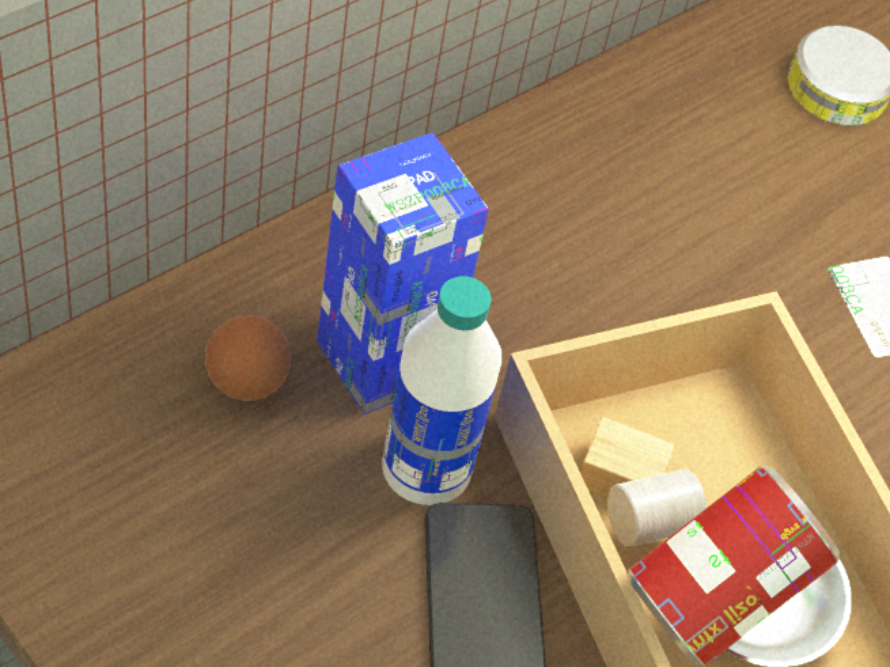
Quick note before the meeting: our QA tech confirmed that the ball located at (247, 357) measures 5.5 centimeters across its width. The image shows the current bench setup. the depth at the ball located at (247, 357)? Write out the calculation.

Actual size ≈ 5.5 cm (your figure)
Endpoints: (205, 357), (290, 357)
Apparent size = 290 − 205 = 85 px
Focal length ≈ 1760 px
Distance from the camera = focal length × actual size / apparent size = 1760 × 5.5 / 85 = 113.9 cm
